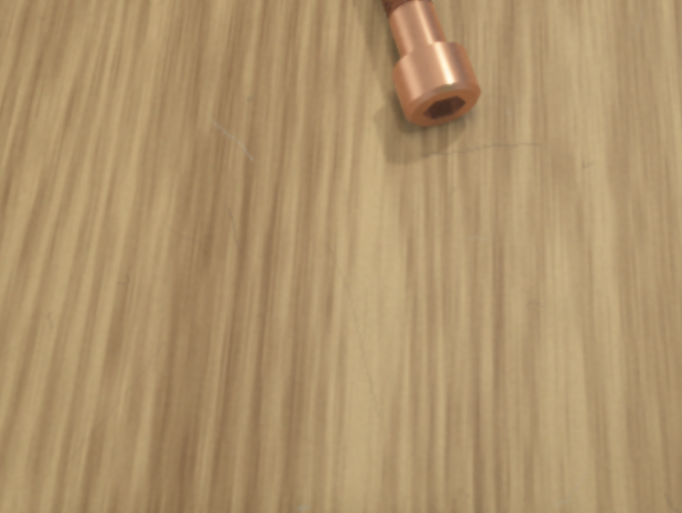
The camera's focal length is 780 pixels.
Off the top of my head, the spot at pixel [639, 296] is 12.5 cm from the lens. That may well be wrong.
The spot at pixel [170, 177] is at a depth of 15.7 cm.
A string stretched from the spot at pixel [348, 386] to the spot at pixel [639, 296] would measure 5.6 cm.
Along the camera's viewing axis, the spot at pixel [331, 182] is 15.5 cm out.
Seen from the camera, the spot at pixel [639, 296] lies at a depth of 14.5 cm.
